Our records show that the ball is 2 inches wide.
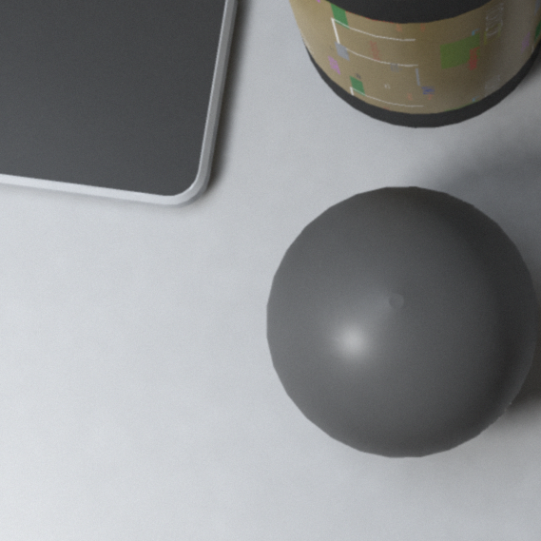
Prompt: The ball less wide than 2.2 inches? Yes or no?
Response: Yes

